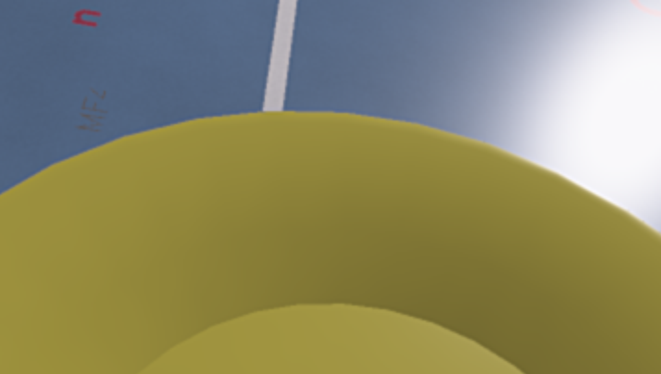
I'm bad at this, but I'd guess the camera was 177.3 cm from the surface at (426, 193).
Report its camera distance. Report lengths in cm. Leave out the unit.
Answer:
18.9
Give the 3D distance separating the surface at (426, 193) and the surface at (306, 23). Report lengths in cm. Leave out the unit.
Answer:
6.9
